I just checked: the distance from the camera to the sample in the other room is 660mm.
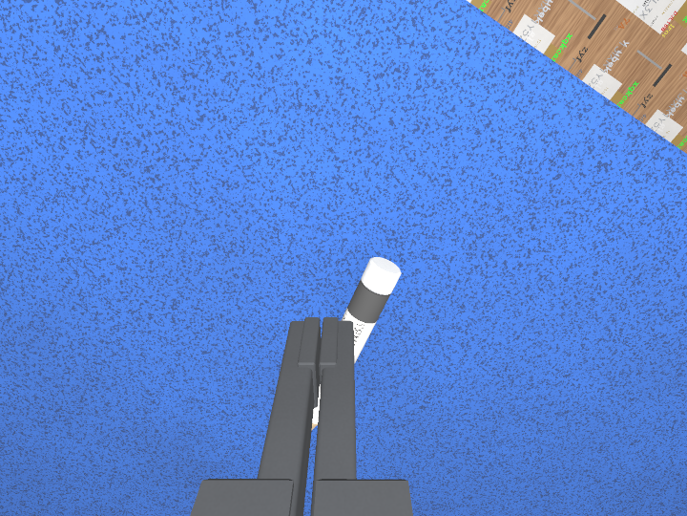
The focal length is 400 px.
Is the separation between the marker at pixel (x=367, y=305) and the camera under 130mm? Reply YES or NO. NO.
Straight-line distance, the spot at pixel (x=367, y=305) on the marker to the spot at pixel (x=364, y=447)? About 118mm.
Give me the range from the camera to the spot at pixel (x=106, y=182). About 180mm.
